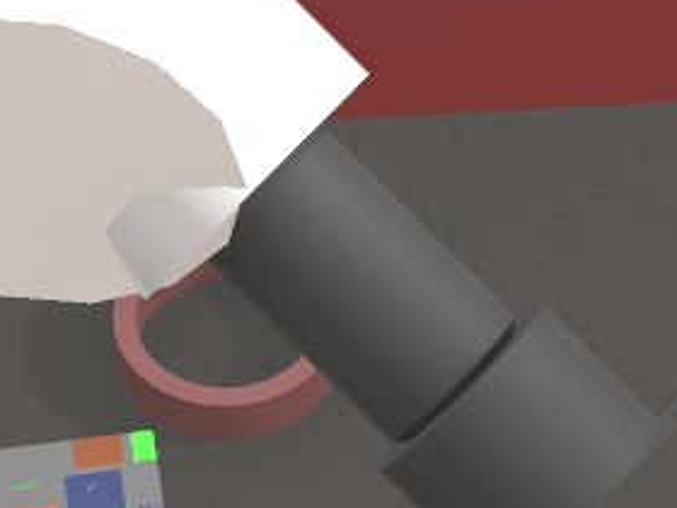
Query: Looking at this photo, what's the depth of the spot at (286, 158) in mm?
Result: approx. 854 millimeters
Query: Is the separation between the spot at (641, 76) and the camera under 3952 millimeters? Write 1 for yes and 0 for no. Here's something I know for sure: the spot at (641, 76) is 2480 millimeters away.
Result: 1
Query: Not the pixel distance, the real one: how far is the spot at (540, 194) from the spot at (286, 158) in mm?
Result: approx. 634 millimeters
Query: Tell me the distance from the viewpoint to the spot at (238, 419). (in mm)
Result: approx. 1422 millimeters
